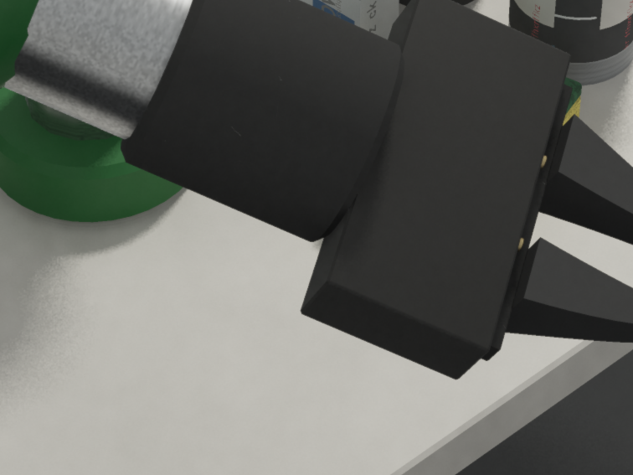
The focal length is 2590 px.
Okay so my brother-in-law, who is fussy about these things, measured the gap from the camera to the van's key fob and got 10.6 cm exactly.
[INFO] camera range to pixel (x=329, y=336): 113.6 cm
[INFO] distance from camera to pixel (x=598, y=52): 123.2 cm
